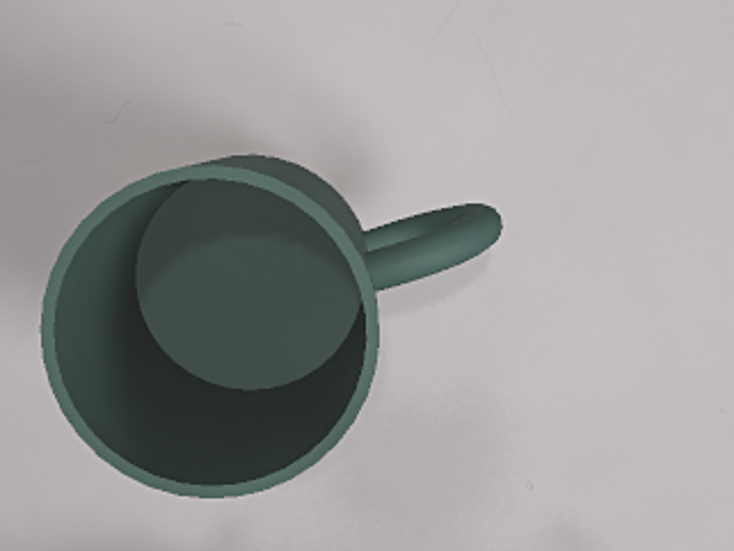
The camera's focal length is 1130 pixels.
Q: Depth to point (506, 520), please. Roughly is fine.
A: Approx. 14 inches.
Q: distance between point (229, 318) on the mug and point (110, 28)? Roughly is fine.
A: Approx. 4 inches.
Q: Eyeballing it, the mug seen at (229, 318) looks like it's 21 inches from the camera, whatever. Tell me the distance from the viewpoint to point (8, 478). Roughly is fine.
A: Approx. 14 inches.
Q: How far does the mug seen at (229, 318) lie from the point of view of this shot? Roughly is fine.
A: Approx. 14 inches.
